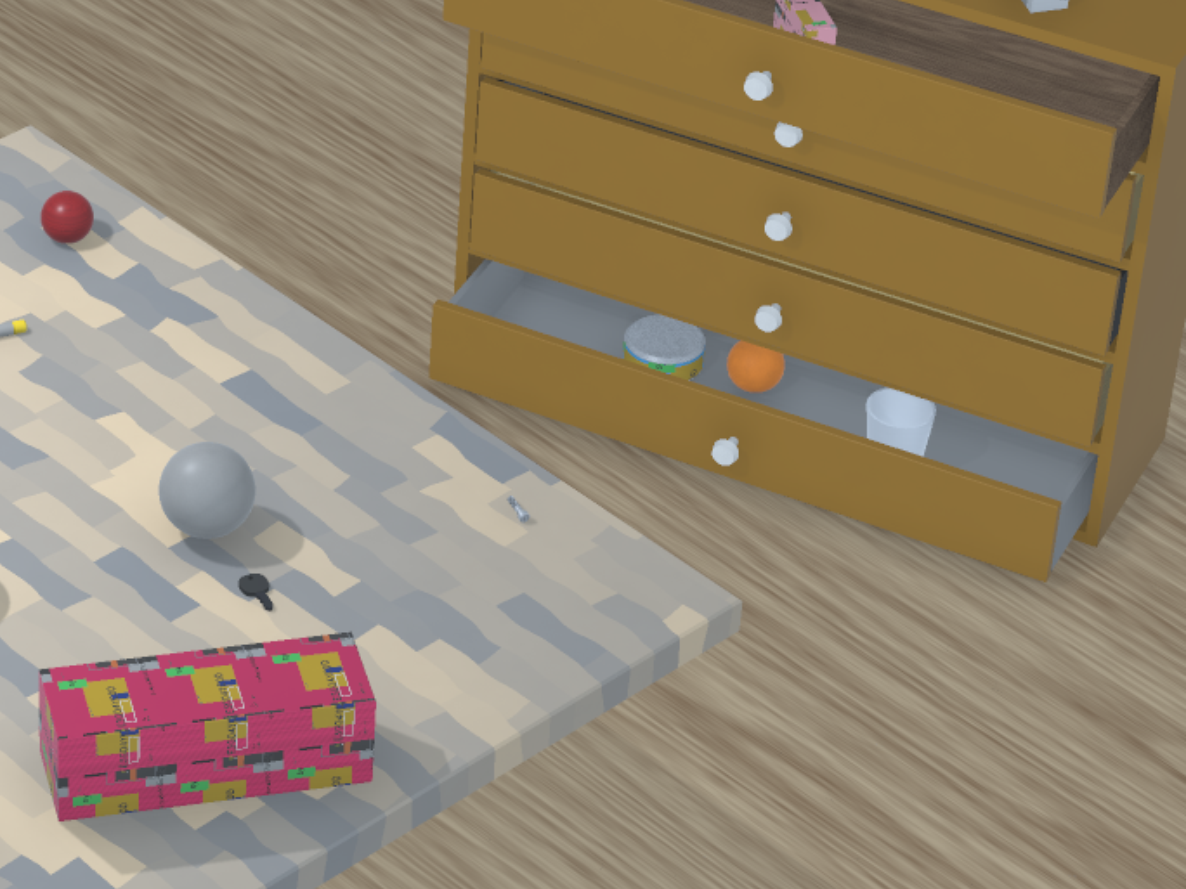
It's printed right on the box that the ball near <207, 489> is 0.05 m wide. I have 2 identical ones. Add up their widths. 0.1 m
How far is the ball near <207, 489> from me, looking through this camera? about 2.54 m
